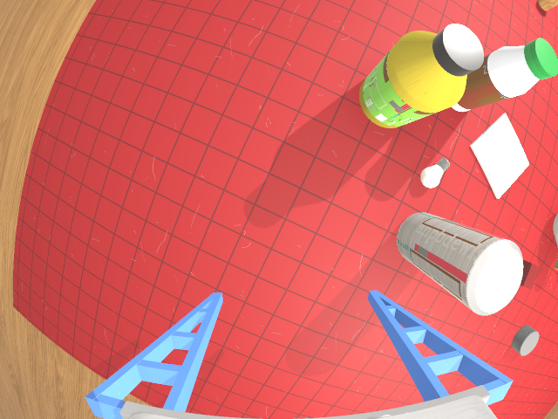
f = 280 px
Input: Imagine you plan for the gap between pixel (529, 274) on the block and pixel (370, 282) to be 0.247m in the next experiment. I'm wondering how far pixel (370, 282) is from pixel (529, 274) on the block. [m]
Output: Estimated: 0.224m.
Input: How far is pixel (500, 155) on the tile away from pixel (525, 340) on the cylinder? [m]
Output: ~0.266m
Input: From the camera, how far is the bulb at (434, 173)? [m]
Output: Its depth is about 0.242m.
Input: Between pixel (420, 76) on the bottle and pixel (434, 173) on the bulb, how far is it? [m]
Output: Looks like 0.123m.
